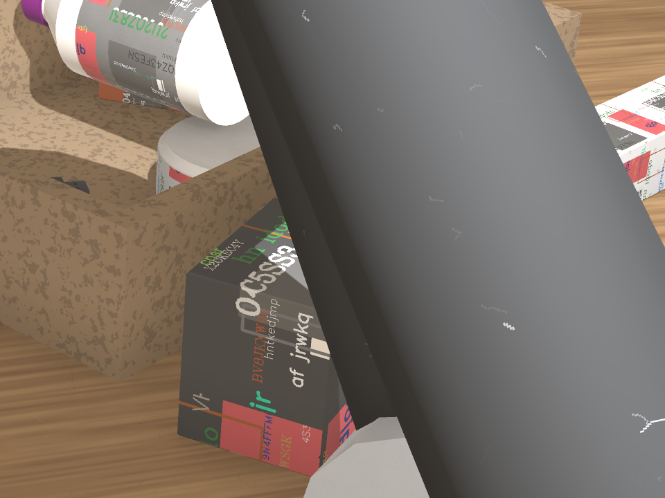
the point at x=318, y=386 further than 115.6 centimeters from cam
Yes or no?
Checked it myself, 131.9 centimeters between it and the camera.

yes

